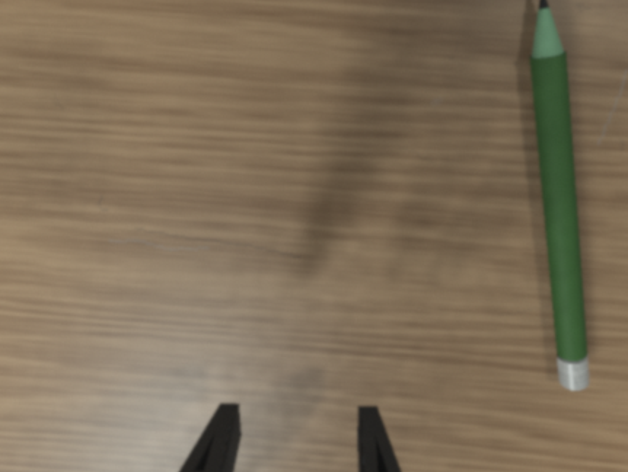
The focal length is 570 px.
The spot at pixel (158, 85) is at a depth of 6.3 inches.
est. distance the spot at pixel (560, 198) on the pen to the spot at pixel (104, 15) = 5.4 inches
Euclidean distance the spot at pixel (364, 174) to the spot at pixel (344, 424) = 3.7 inches
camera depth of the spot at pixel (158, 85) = 6.3 inches
